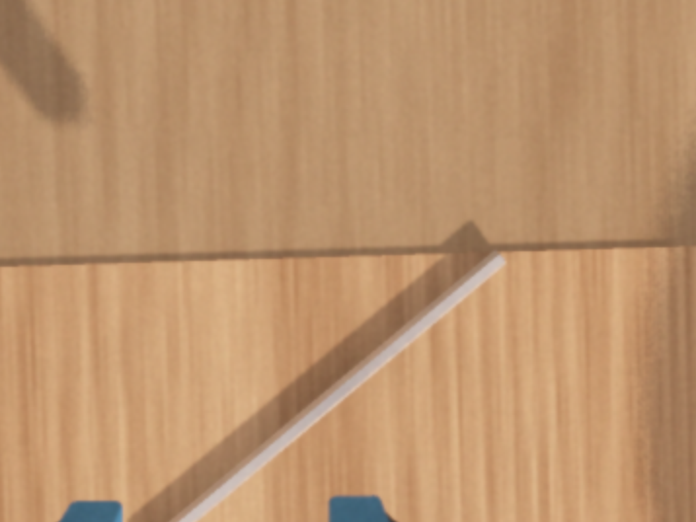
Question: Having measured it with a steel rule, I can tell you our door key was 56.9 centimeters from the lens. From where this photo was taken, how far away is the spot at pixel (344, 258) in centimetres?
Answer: 17.1 centimeters

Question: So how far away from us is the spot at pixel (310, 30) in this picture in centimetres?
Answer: 16.8 centimeters

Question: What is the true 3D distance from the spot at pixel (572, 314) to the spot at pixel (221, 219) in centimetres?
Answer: 6.6 centimeters

